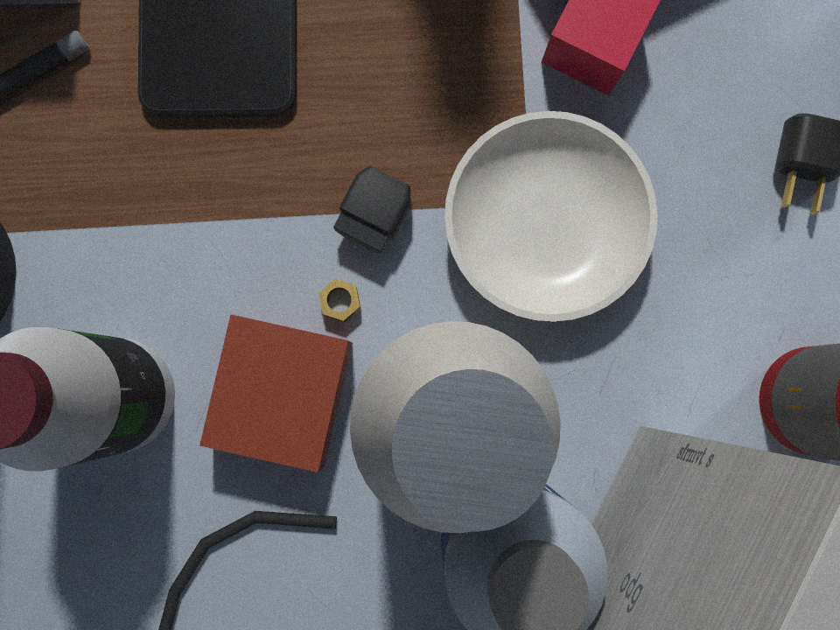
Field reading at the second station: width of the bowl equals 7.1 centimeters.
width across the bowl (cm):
7.1
